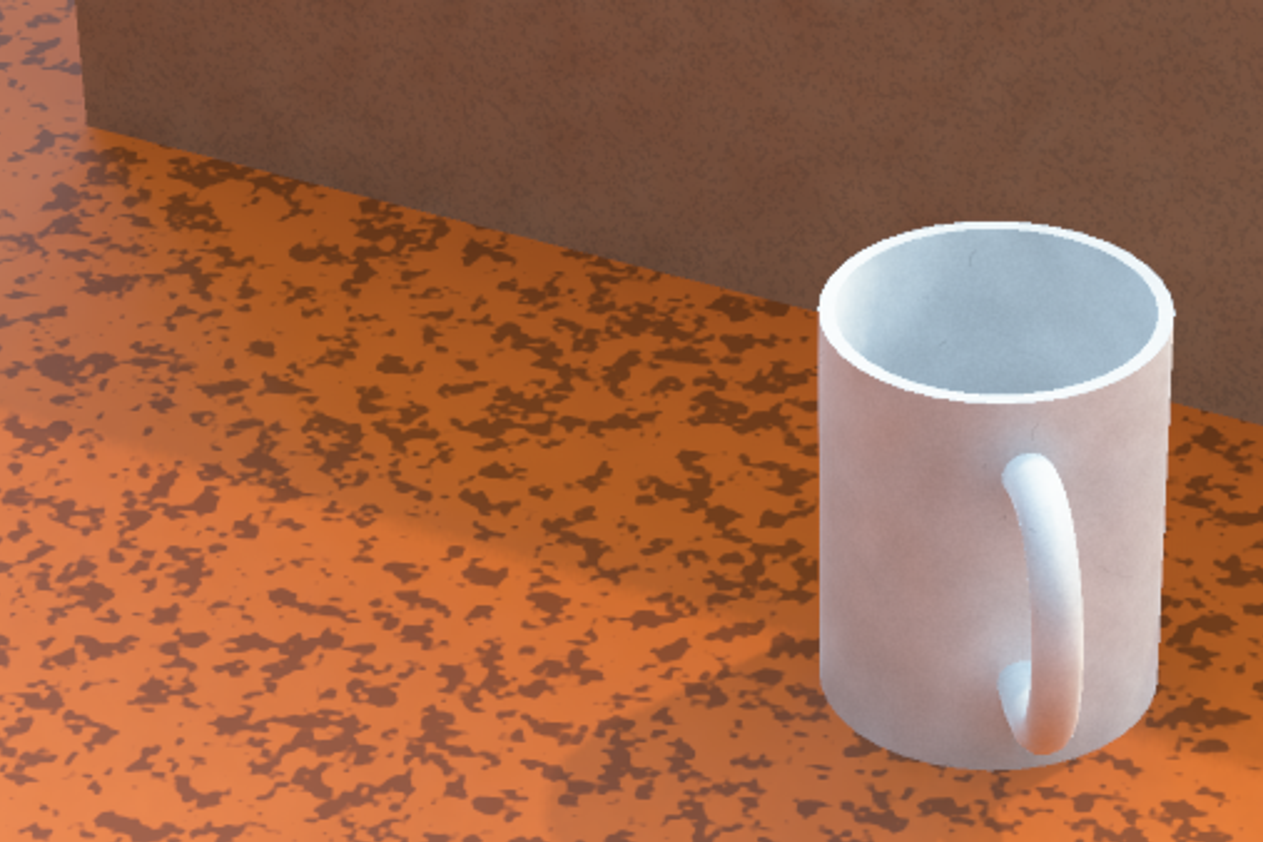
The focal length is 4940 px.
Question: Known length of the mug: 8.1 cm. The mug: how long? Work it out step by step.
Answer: Actual span ~ 8.1 cm, as given
So the length is 8.1 cm.
